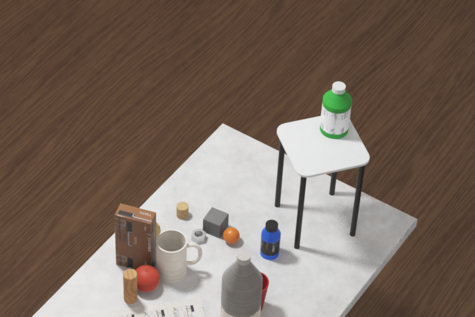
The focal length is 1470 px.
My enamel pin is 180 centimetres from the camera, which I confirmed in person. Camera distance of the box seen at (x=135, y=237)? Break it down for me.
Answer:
True size ≈ 9.6 cm
Edge pixels: (115, 236), (156, 236)
Size in pixels = 156 − 115 = 41 px
Distance = focal length × true size ÷ size in pixels = 1470 × 9.6 ÷ 41 = 344.2 cm
